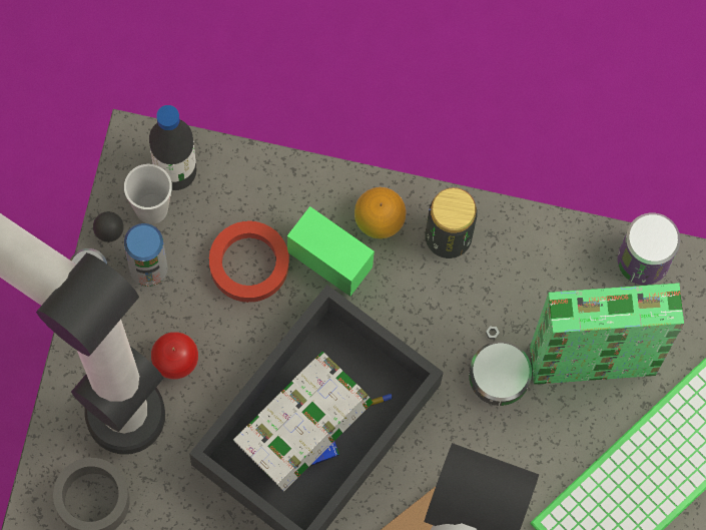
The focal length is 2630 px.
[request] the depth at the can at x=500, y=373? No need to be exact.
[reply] 3.6m
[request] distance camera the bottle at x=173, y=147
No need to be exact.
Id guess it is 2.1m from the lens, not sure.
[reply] 3.6m
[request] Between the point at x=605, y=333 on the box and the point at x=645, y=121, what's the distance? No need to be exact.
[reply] 1.2m
